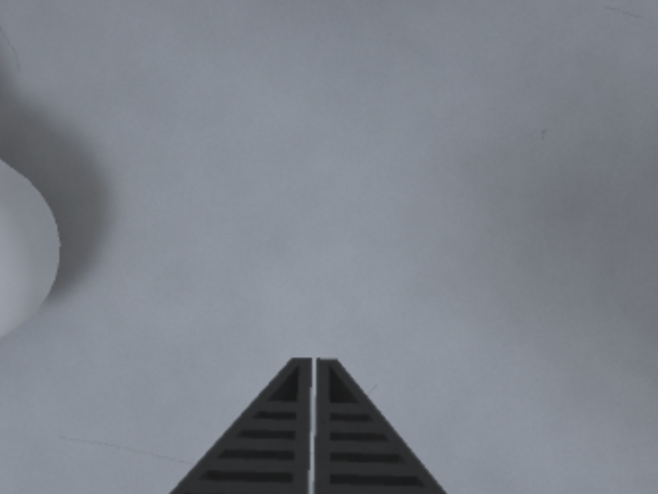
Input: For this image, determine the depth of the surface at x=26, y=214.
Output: around 21.4 centimeters
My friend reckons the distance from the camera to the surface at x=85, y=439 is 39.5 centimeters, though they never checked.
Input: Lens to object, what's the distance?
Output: around 25.5 centimeters
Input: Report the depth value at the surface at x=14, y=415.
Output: around 25.8 centimeters
